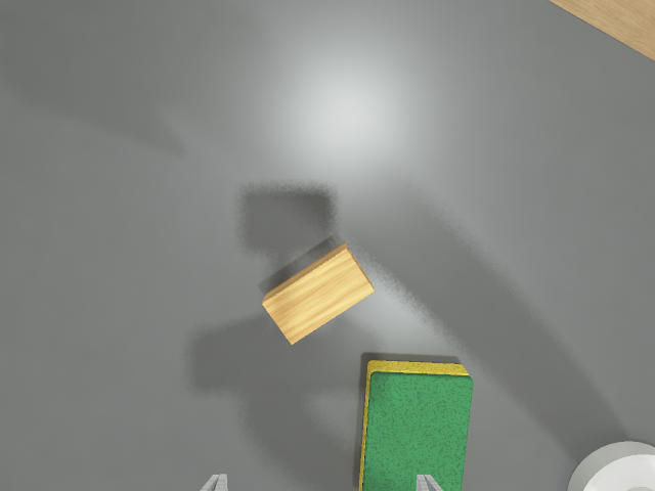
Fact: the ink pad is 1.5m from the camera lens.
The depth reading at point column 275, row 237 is 0.339m.
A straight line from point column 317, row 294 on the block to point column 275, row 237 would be 0.053m long.
